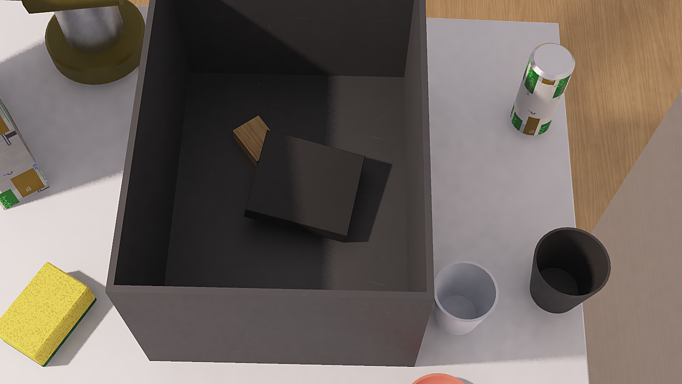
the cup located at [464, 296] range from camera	102.9 centimeters
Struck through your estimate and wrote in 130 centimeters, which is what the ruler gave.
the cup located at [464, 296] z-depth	130 centimeters
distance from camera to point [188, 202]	136.9 centimeters
